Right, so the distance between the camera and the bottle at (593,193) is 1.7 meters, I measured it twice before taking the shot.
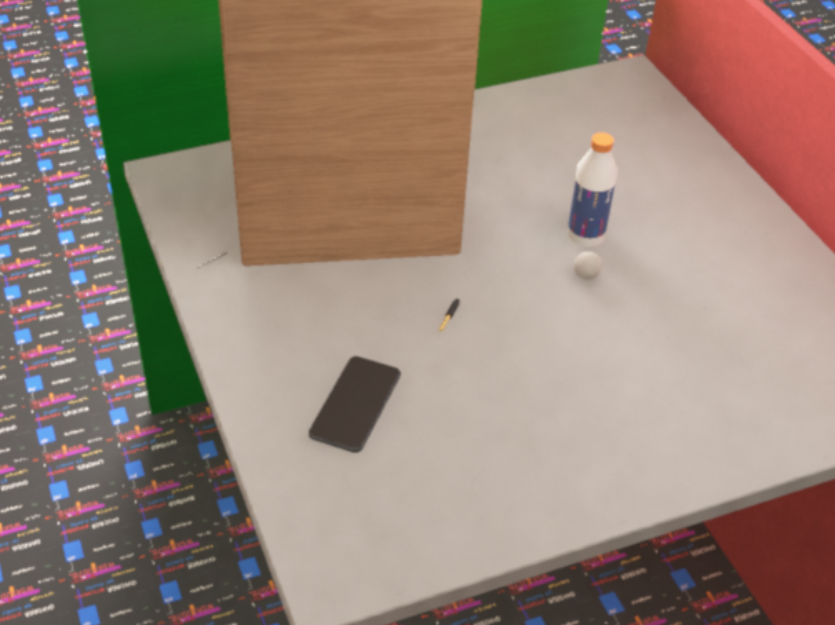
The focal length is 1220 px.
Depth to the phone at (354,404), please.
About 1.5 meters

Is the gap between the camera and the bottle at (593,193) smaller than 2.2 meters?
Yes

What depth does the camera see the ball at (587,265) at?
About 1.7 meters

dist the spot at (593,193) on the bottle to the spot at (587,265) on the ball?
About 0.1 meters

